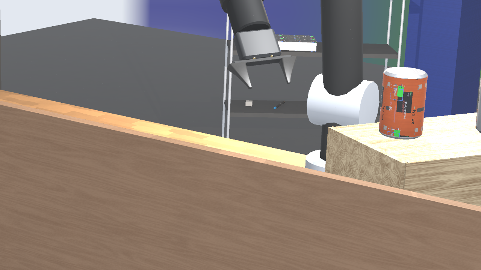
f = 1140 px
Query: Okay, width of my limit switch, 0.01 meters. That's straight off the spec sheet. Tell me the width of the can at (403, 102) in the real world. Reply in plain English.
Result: Something like 0.07 meters.
